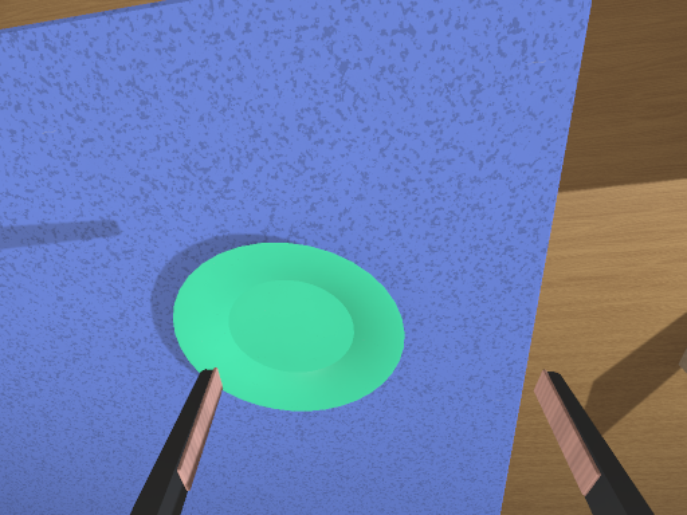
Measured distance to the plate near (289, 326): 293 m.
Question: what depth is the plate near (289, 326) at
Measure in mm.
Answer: It looks closer to 293 mm, so I'd double-check that 293 m.

